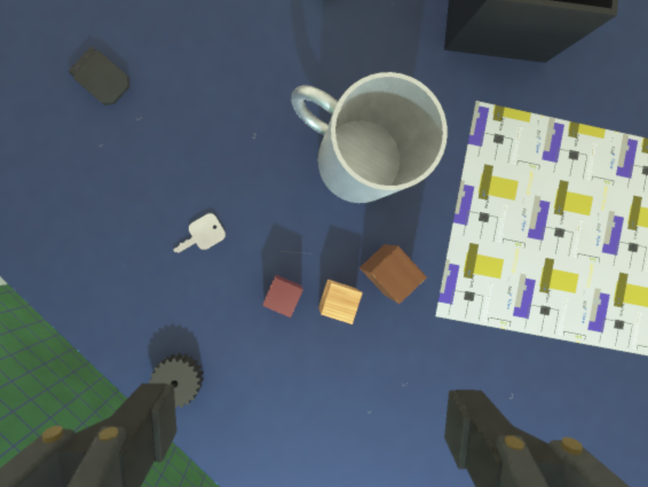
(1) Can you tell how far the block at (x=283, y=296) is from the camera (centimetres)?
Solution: About 33.5 cm
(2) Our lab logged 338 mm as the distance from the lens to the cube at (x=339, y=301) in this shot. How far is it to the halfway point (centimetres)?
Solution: 16.9 cm
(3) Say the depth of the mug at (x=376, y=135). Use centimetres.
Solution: About 36.3 cm
